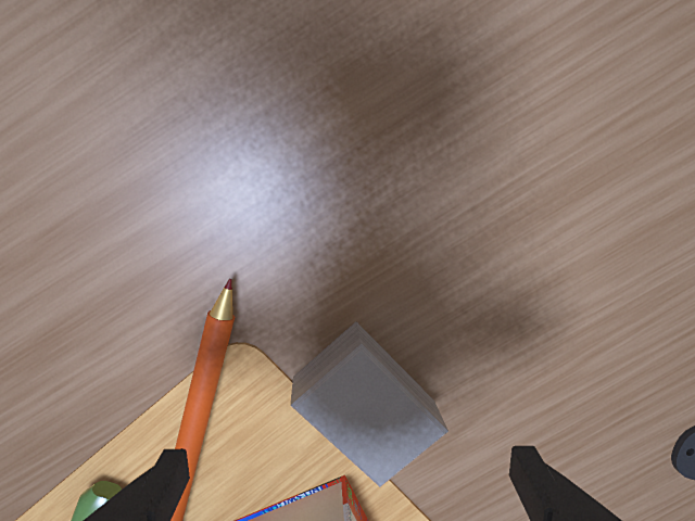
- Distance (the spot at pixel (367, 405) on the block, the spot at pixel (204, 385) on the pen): 6.3 centimeters.
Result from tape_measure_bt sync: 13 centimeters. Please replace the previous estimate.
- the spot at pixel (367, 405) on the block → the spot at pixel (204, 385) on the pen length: 13 centimeters.
